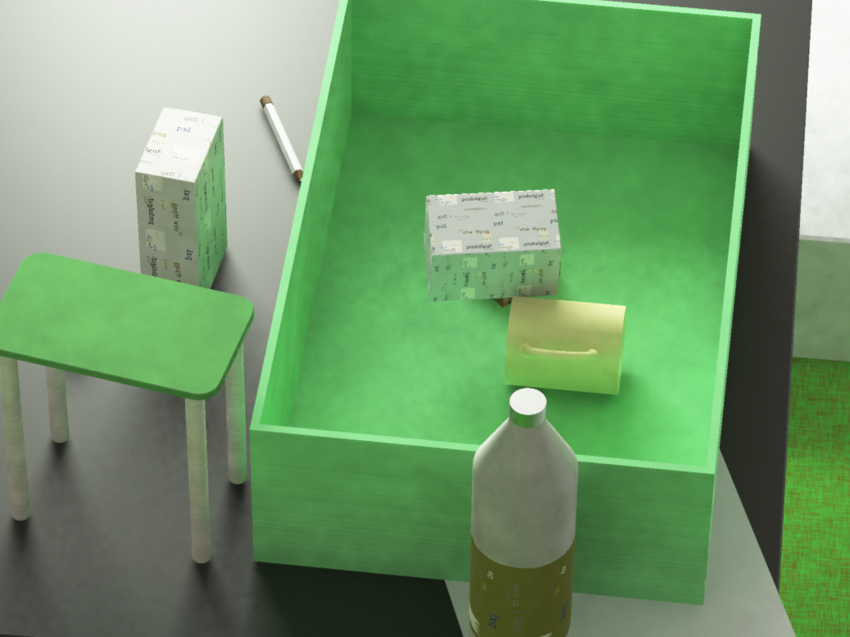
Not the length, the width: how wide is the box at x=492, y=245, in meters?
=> 0.12 m
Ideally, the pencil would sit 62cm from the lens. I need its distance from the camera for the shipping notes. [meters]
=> 4.1 m
